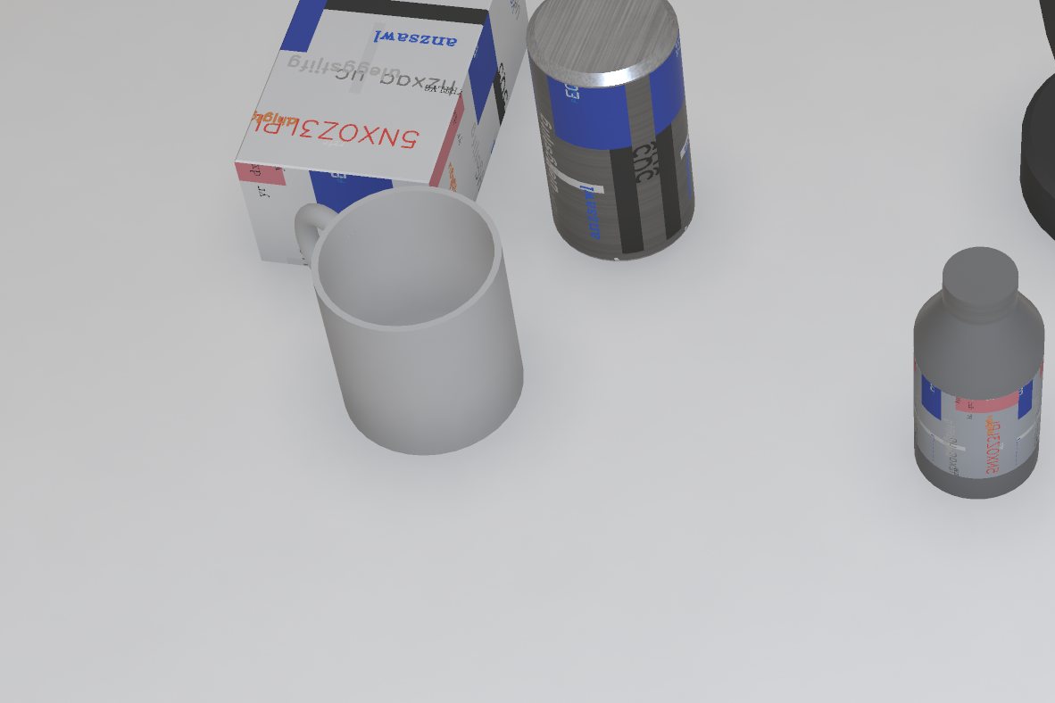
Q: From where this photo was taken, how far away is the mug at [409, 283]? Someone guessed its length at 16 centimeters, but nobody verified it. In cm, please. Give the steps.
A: Physical size: about 11.7 cm
Endpoints: (389, 189), (438, 454)
Size in the image = sqrt((438 - 389)^2 + (454 - 189)^2) = 269 px
Focal length: about 2850 px
Depth = focal length * physical size / size in the image = 2850 * 11.7 / 269 = 124.0 cm
